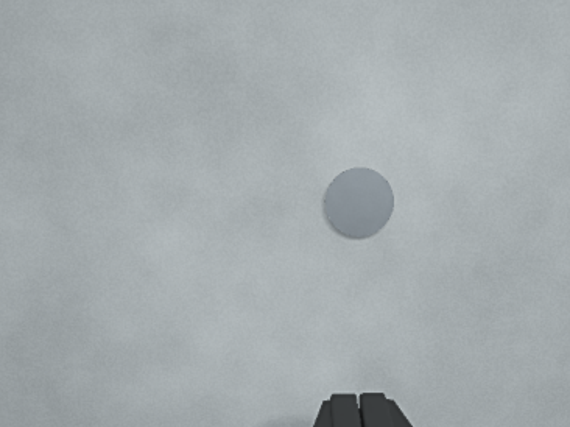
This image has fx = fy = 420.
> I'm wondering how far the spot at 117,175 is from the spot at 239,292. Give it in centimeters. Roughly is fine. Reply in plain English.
Estimated: 5 cm.
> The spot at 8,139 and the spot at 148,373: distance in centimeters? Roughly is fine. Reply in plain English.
It's about 9 cm.
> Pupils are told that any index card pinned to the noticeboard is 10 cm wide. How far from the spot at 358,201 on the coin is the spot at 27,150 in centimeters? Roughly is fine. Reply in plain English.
Around 11 cm, point to point.
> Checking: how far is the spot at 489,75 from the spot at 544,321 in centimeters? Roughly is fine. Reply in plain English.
roughly 8 cm
